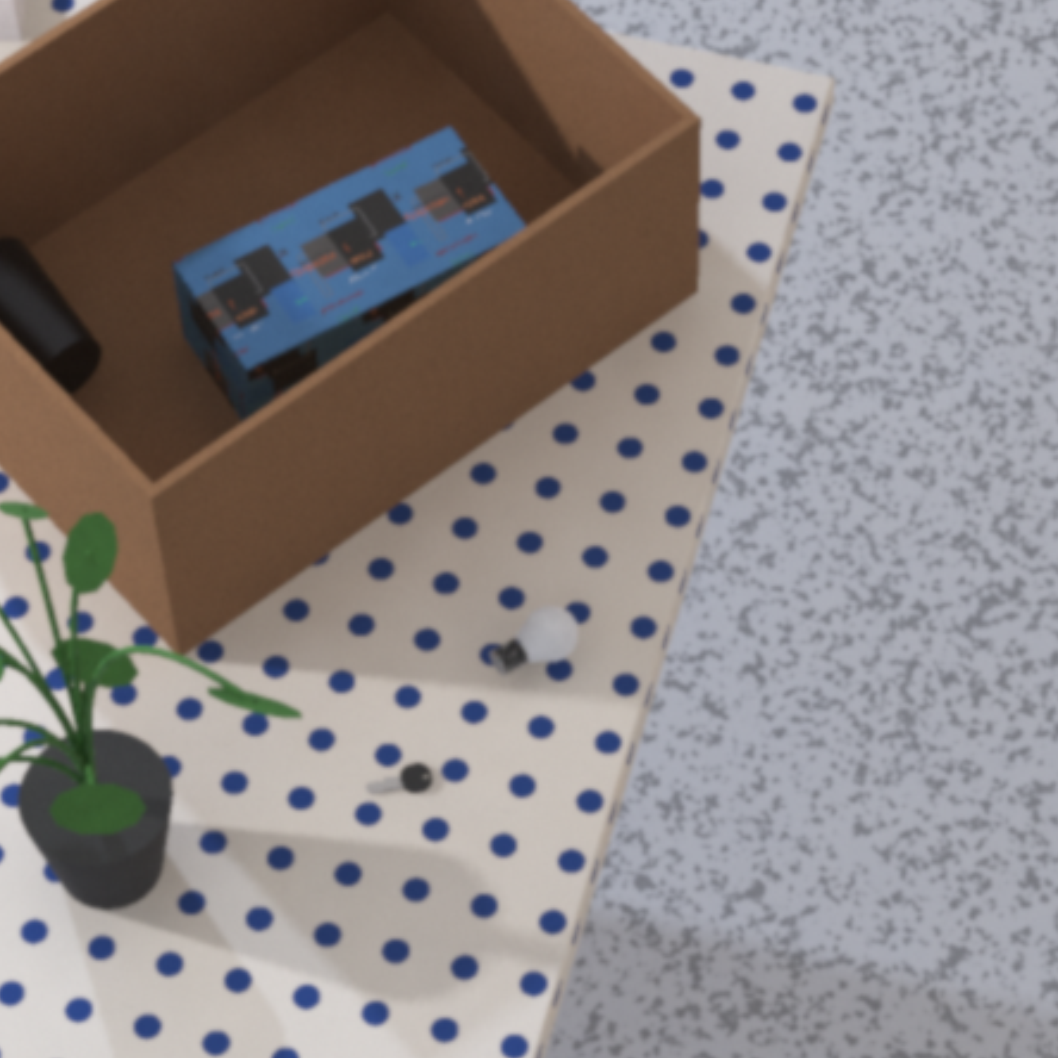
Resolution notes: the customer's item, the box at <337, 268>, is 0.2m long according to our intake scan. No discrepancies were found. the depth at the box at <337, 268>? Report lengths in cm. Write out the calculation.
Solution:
Actual span = 20.0 cm, as given
Edges: (194, 352), (473, 160)
Apparent span = sqrt((473 - 194)^2 + (352 - 160)^2) = 339 px
Focal length ≈ 4300 px
Depth = focal length * actual span / apparent span = 4300 * 20.0 / 339 = 253.7 cm
